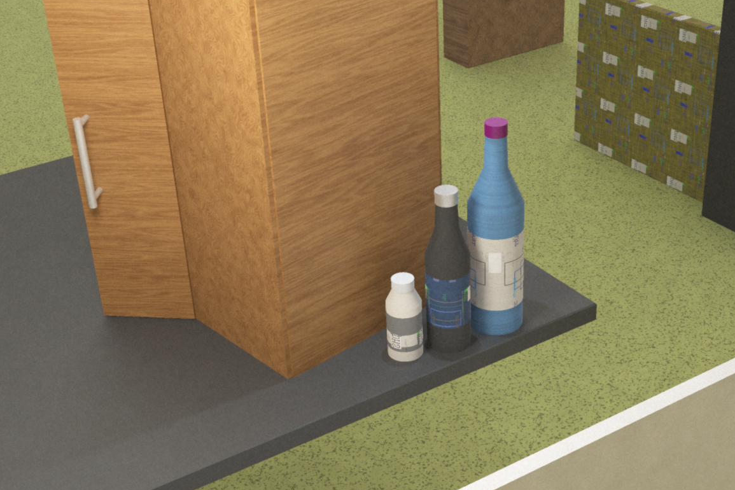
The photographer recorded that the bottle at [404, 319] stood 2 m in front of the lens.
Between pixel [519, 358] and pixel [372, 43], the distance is 1.9 m.
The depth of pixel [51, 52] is 6.3 m.
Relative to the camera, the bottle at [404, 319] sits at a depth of 2 m.
